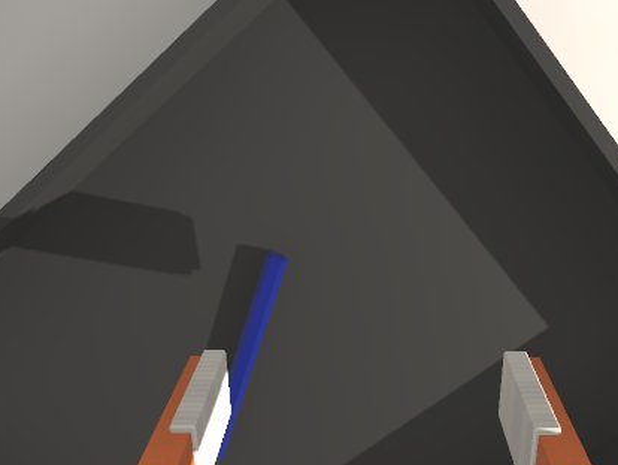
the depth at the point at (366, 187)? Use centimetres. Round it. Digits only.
20
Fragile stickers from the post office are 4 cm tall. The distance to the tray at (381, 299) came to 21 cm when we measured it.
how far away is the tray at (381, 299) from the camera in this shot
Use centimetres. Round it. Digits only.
21
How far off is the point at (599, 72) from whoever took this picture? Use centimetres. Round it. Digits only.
19
